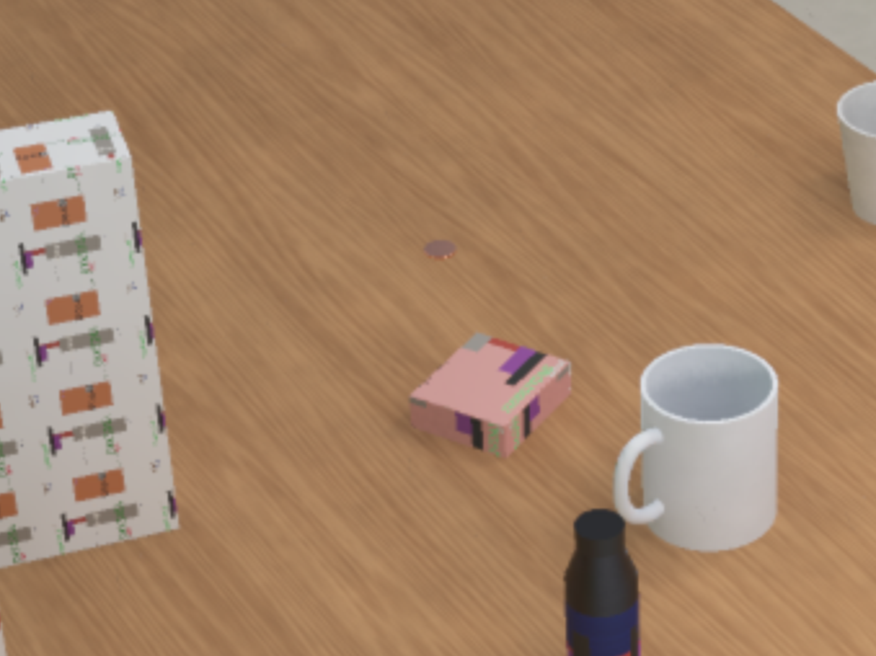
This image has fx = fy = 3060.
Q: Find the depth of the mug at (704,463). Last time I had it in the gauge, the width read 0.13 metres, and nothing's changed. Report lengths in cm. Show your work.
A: Actual size ~ 13.0 cm (from the question)
Edges: (626, 446), (776, 446)
Size in the image = 776 - 626 = 150 px
Depth = focal length * actual size / size in the image = 3060 * 13.0 / 150 = 265.2 cm
